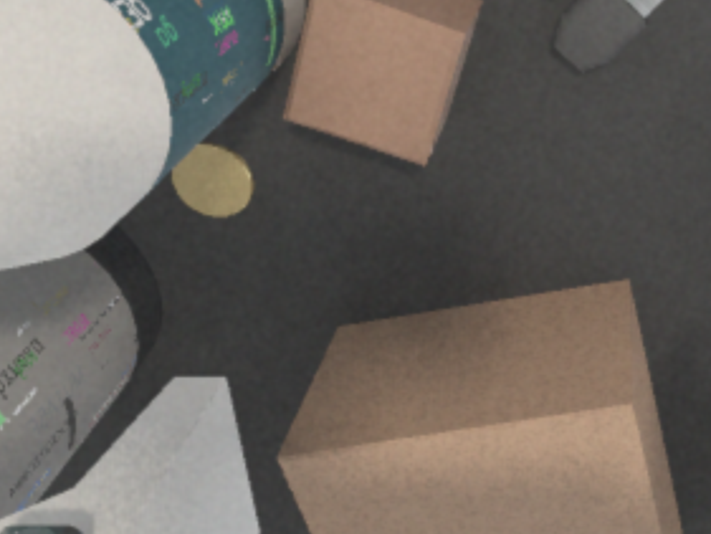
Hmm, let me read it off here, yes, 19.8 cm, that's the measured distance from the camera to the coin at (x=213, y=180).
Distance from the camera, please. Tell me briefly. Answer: 19.8 cm from the camera.
